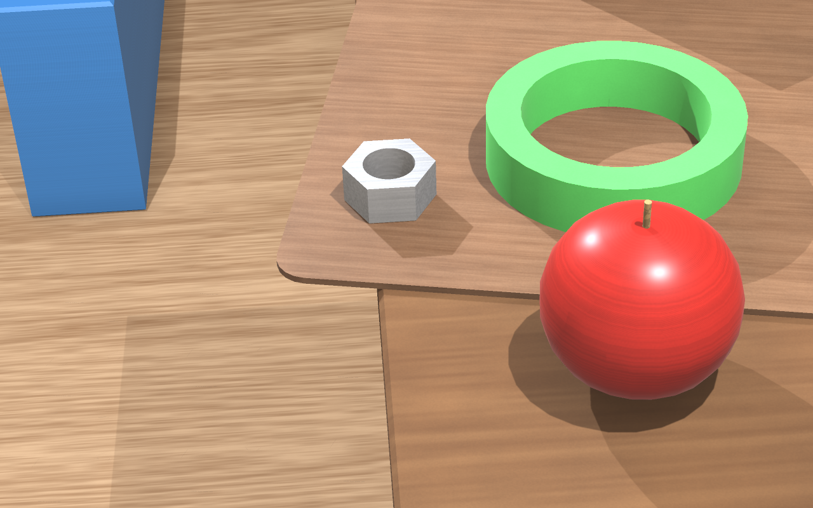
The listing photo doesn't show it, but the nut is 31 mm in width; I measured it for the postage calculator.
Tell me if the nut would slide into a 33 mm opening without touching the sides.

yes

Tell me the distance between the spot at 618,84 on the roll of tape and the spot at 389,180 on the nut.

101 mm

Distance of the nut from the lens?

568 mm

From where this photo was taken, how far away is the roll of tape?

616 mm

